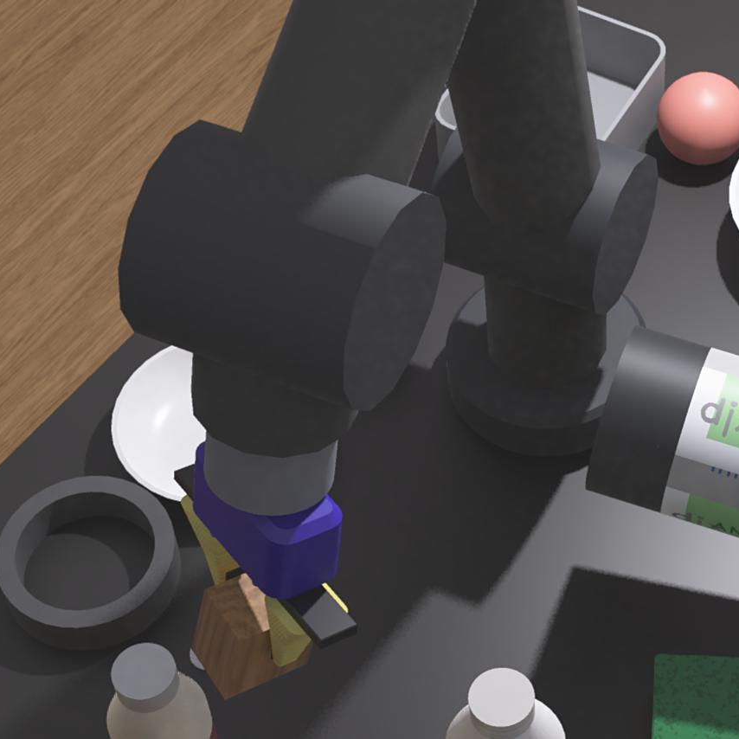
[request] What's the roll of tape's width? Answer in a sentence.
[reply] The physical width of the roll of tape comes out to 0.1 m.
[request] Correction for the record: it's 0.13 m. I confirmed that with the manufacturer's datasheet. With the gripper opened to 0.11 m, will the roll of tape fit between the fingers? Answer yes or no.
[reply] no
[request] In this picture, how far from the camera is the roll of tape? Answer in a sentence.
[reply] The distance from the camera to the roll of tape is 1.76 m.
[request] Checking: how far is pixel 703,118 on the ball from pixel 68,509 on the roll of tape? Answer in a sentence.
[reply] The vector from pixel 703,118 on the ball to pixel 68,509 on the roll of tape has a length of 0.6 m.
